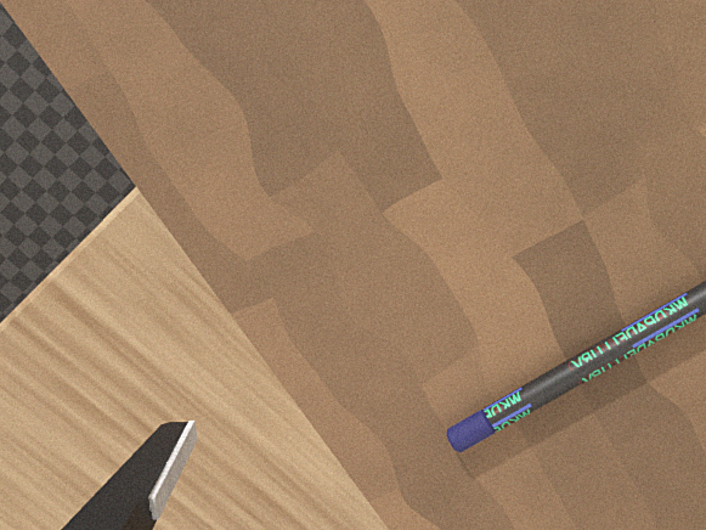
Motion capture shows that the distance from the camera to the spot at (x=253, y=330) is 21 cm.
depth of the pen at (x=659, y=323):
20 cm
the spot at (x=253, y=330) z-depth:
21 cm
